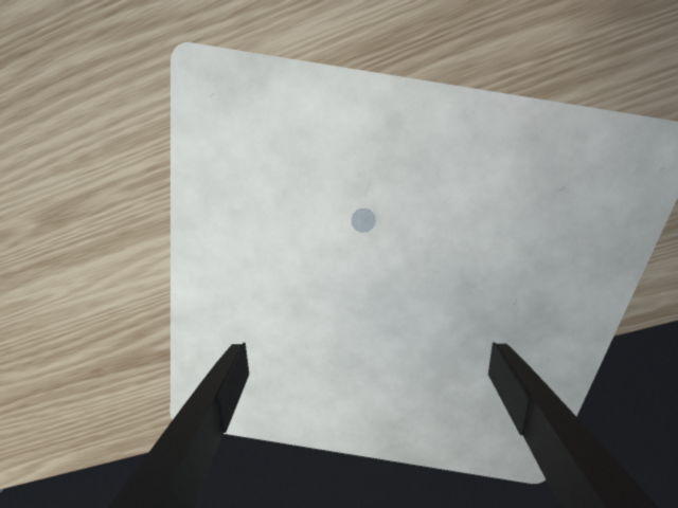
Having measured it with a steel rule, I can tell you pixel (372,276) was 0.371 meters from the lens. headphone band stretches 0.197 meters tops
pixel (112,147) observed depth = 0.343 meters
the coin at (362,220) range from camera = 0.351 meters
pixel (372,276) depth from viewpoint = 0.371 meters
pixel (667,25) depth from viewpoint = 0.289 meters
